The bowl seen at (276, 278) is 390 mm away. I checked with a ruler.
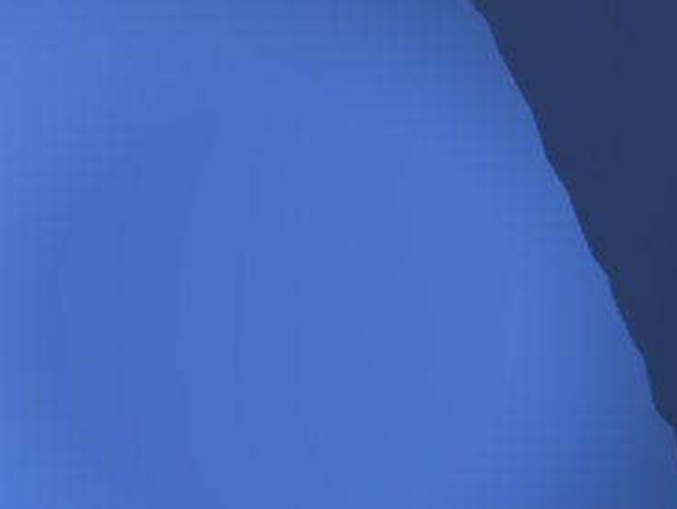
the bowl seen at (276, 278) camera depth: 390 mm
